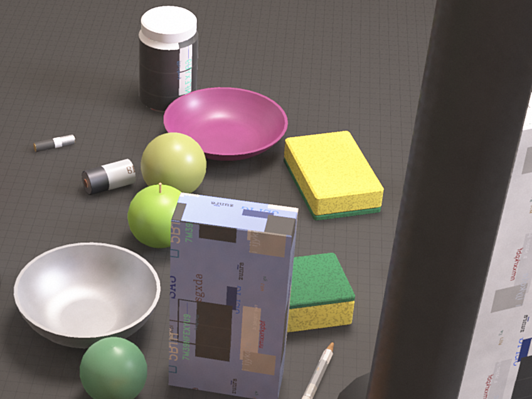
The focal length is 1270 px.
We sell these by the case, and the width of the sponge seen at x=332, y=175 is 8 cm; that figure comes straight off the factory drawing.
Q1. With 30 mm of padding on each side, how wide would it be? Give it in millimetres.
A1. 140

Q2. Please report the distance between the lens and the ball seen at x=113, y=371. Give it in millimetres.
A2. 1035

